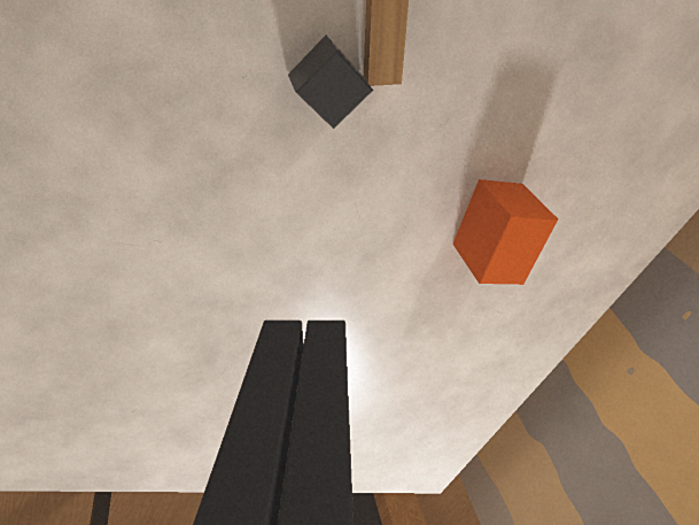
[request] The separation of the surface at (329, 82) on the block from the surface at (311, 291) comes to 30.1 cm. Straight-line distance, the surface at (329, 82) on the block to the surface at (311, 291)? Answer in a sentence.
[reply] From the surface at (329, 82) on the block to the surface at (311, 291) it is 30.1 cm.
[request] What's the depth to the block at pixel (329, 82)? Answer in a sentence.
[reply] In camera coordinates, the block at pixel (329, 82) has a depth of 46 cm.
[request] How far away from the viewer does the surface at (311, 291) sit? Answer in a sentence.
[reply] The range from the camera to the surface at (311, 291) is 68.1 cm.
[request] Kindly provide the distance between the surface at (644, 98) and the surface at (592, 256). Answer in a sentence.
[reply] Between the surface at (644, 98) and the surface at (592, 256), the distance is 24.7 cm.
